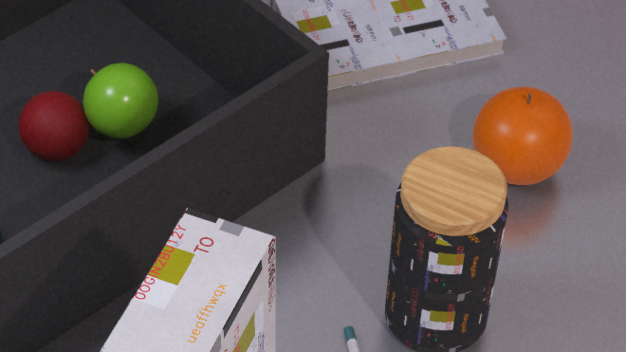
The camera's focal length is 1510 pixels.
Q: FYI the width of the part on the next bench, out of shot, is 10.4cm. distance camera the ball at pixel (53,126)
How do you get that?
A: Real span ≈ 5.6 cm
Opposite edges: (18, 126), (88, 126)
Span in the image = 88 - 18 = 70 px
Distance = focal length · real span / span in the image = 1510 · 5.6 / 70 = 120.8 cm
